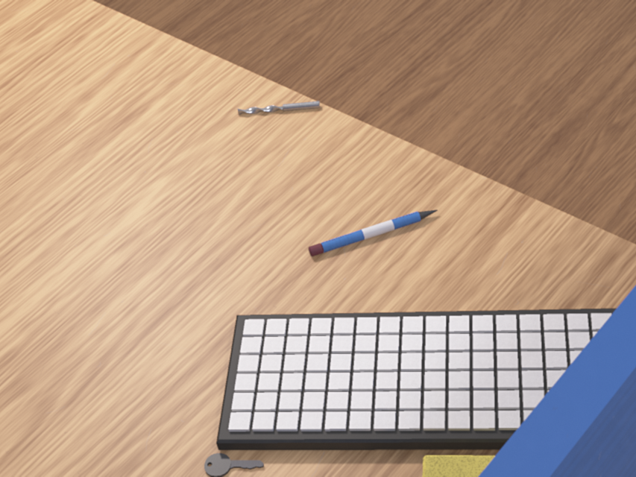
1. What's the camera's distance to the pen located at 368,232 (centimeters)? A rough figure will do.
roughly 112 centimeters
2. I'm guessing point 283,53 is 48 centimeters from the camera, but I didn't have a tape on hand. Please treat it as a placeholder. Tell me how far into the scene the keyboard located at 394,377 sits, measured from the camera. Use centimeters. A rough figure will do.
roughly 99 centimeters
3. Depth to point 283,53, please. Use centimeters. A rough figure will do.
roughly 263 centimeters
